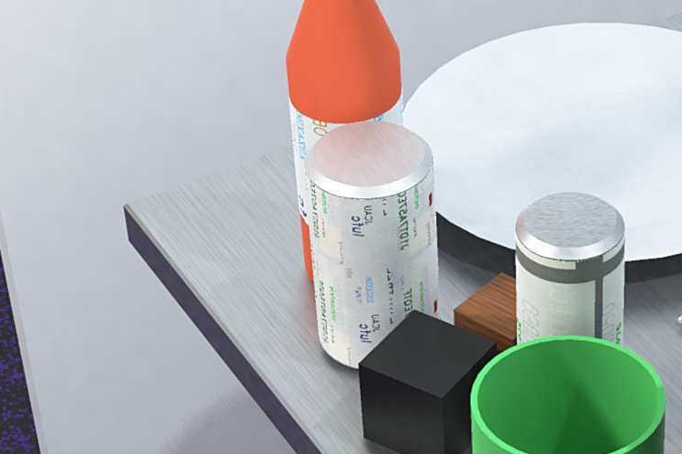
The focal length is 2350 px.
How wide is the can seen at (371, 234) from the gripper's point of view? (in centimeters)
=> 6.4
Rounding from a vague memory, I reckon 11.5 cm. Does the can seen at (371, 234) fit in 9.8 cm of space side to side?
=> yes
